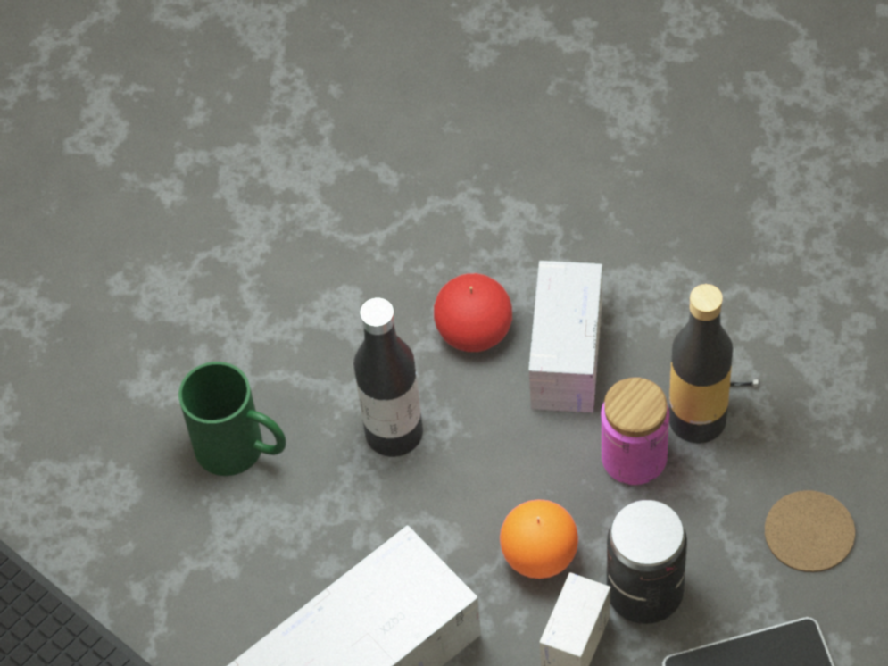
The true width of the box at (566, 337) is 0.2 feet.
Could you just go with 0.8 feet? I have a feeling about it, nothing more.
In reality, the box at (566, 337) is 0.2 feet wide.
